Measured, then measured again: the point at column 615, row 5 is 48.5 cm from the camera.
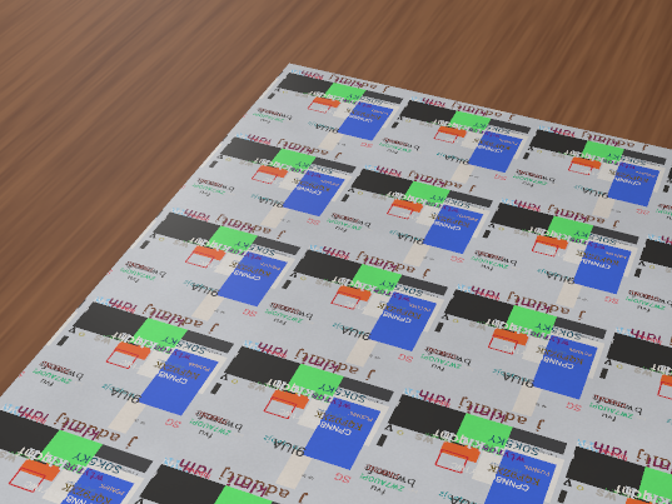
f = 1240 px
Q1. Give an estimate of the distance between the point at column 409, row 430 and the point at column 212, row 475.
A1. ~5 cm

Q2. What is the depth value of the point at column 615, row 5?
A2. 48.5 cm

